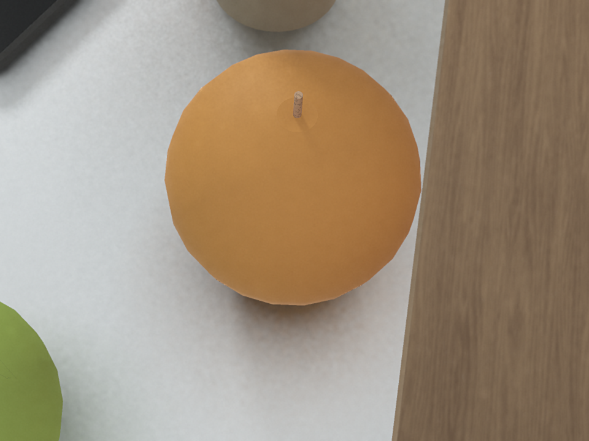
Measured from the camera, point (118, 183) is 335 mm away.
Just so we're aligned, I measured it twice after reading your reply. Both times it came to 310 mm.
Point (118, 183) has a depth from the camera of 310 mm.
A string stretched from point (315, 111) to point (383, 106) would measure 23 mm.
